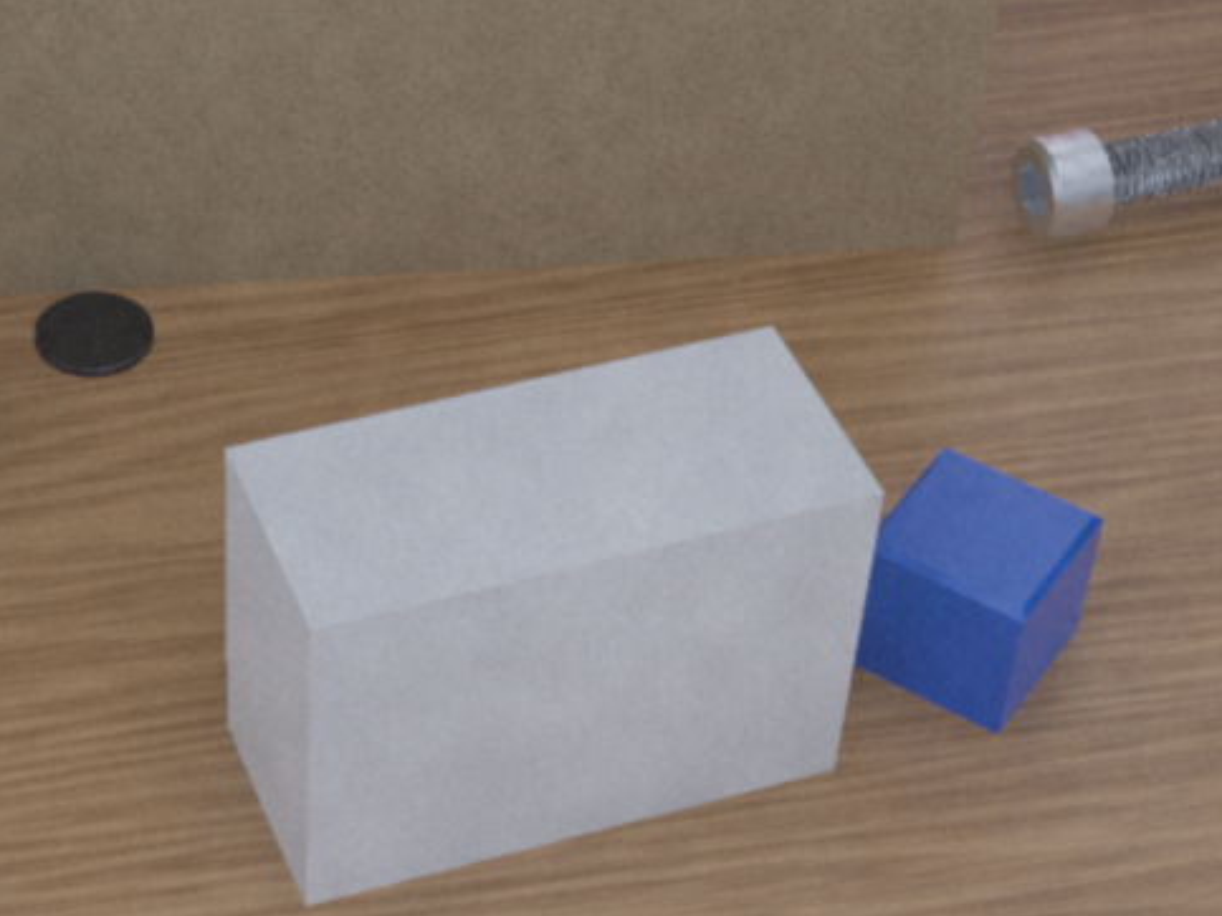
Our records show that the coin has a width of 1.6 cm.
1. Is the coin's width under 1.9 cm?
Yes
